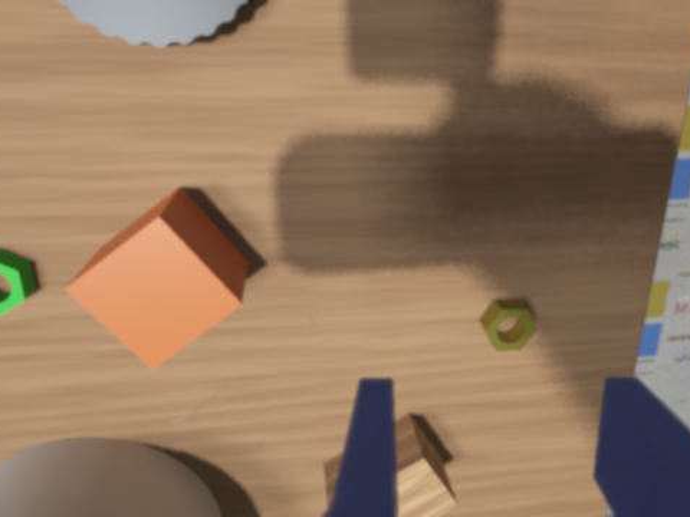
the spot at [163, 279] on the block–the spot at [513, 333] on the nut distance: 120 millimeters
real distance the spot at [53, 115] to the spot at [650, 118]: 181 millimeters
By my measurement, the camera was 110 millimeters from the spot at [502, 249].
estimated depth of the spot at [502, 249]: 110 millimeters
